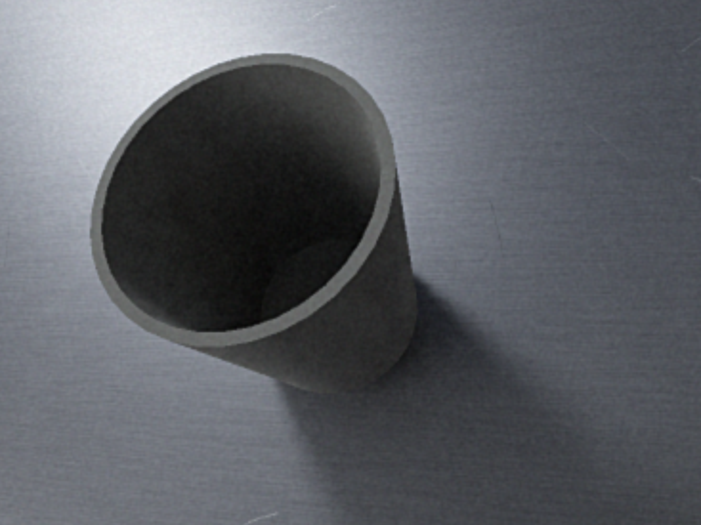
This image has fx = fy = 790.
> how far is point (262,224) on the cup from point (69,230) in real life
92 millimeters
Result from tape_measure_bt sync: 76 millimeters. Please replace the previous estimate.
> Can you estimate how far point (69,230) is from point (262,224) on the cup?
76 millimeters
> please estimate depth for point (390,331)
169 millimeters
